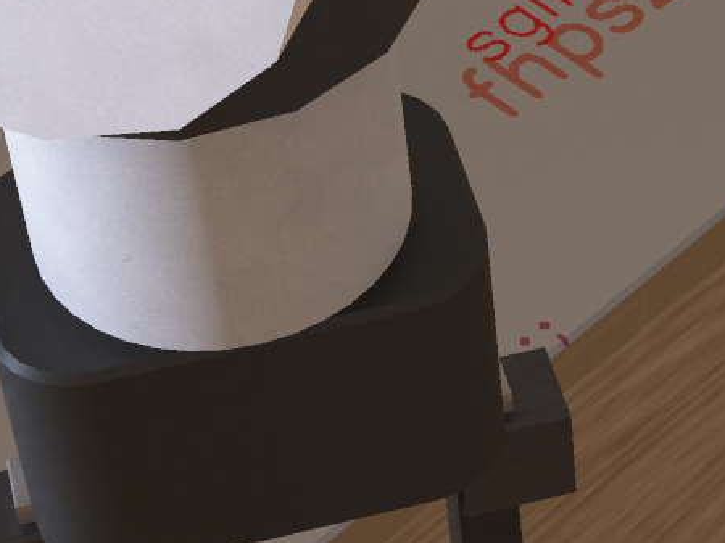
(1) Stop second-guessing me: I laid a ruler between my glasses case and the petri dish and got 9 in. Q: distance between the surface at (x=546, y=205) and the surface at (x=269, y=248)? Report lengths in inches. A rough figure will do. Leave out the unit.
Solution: 22
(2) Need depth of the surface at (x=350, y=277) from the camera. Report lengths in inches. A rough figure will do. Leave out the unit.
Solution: 20
